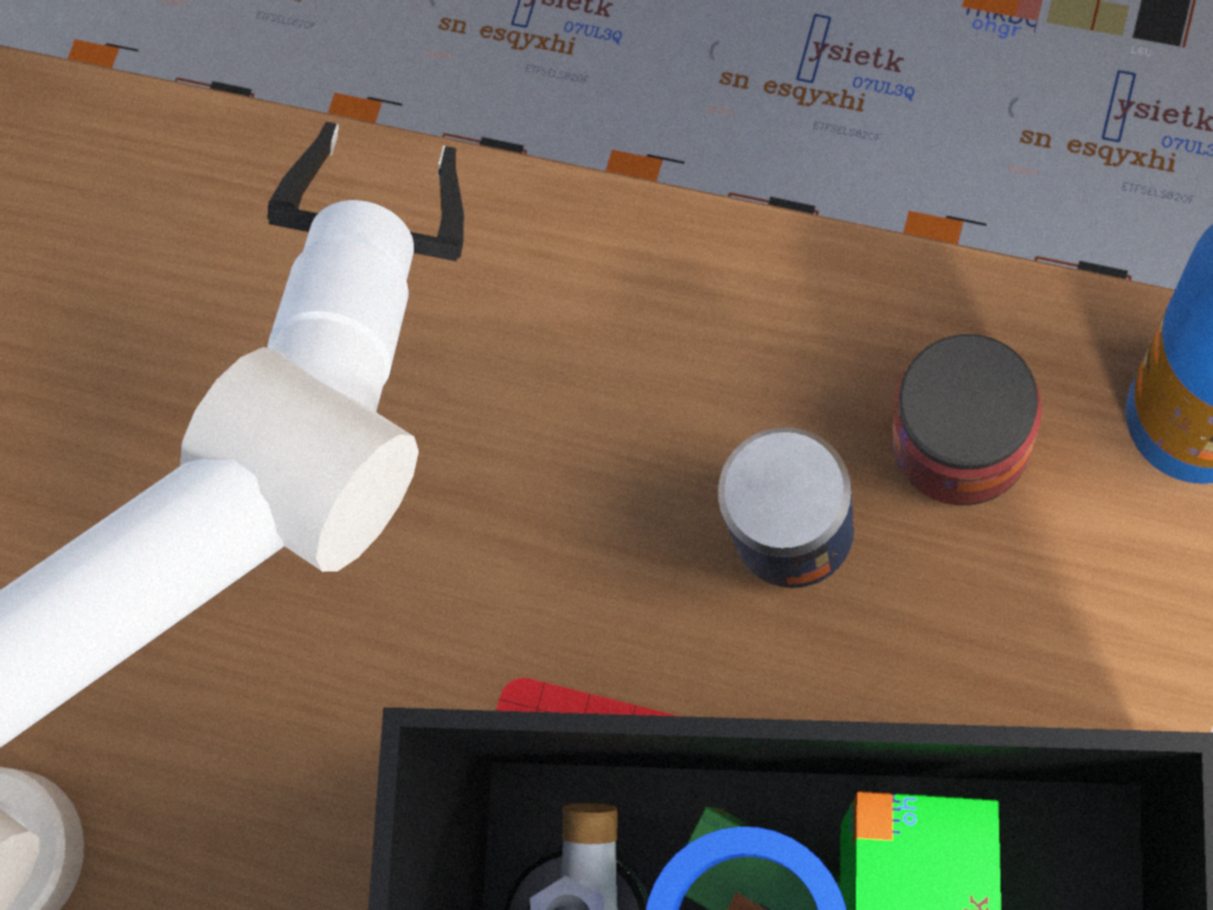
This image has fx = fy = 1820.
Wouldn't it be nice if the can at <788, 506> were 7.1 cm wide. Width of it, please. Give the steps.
Depth ≈ 101.1 cm
Opposite edges: (725, 523), (850, 492)
Size in the image = √((850 - 725)² + (523 - 492)²) = 129 px
Physical size = depth · size in the image / focal length = 101.1 · 129 / 1820 = 7.2 cm
